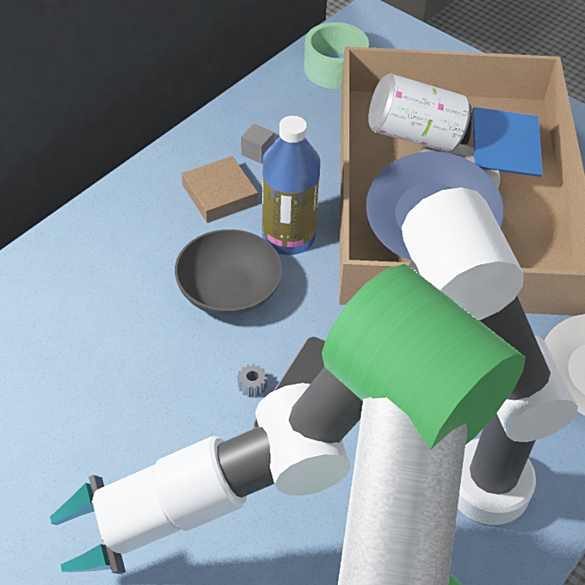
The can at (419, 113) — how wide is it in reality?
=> 7.3cm.
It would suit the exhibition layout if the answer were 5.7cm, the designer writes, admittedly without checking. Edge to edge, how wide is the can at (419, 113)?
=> 7.3cm.
